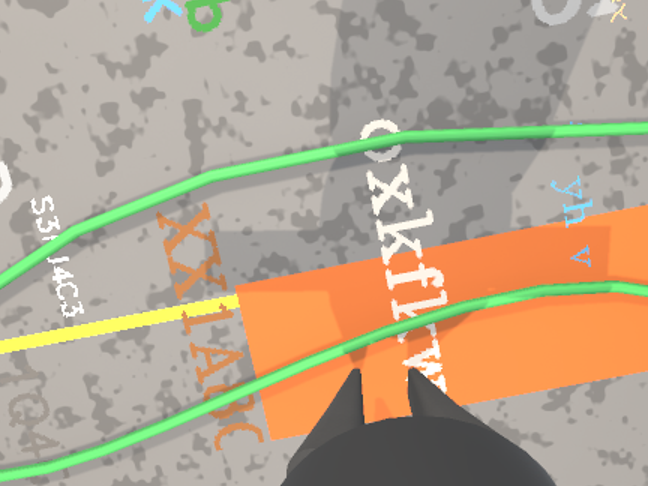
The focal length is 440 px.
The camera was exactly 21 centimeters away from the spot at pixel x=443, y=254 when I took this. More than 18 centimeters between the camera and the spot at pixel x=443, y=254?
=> yes
